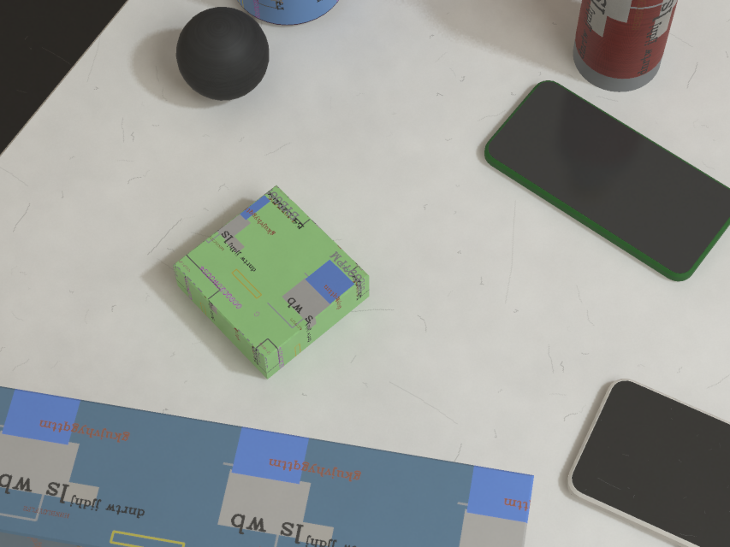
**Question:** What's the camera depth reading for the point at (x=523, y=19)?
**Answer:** 105.6 centimeters

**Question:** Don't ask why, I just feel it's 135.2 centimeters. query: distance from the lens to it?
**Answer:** 105.6 centimeters

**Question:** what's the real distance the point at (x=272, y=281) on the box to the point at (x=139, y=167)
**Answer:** 12.9 centimeters

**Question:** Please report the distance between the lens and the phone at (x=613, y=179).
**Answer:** 99.2 centimeters

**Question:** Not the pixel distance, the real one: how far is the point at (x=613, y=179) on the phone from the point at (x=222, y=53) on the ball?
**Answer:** 24.5 centimeters

